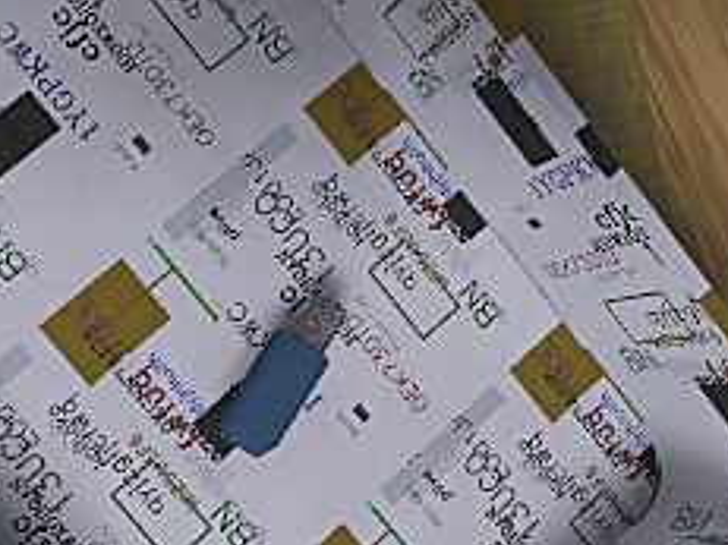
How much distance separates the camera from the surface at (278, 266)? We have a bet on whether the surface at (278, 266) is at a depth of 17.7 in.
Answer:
11.9 in.
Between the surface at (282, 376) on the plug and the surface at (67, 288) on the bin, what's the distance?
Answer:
2.6 in.
